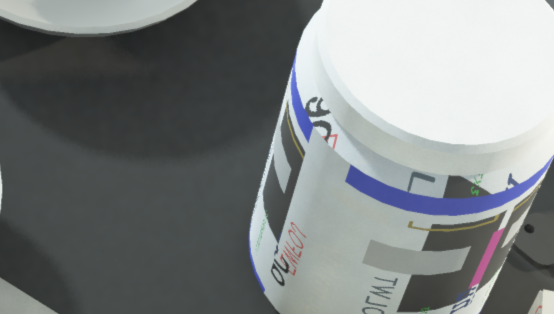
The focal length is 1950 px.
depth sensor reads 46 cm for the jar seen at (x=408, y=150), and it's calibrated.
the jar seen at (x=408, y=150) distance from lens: 46 cm.
